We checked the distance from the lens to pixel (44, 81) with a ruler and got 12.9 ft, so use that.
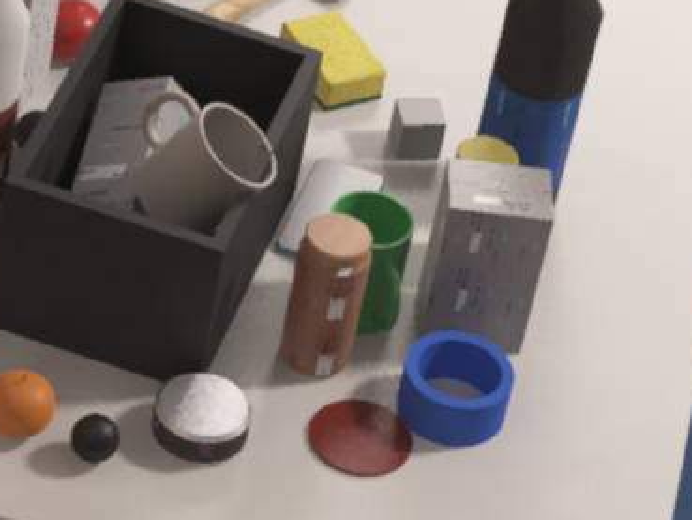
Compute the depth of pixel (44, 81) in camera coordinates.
12.9 ft
